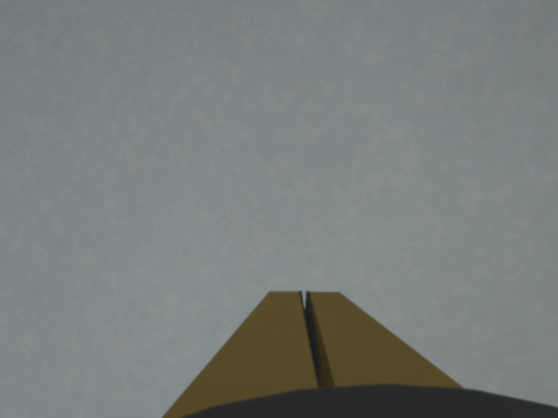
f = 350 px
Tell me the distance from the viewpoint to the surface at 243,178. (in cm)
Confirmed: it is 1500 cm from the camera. 1500 cm can't be right. It looks like about 18.2 cm.
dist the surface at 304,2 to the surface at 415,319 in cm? 16.2 cm
